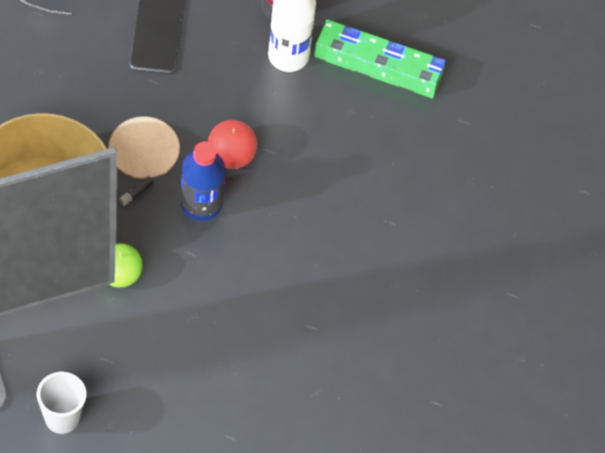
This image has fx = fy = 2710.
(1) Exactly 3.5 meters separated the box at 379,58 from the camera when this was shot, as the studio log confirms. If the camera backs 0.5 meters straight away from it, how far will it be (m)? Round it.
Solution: 4
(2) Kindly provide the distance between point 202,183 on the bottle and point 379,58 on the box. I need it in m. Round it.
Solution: 0.3
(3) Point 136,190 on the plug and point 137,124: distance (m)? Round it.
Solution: 0.1
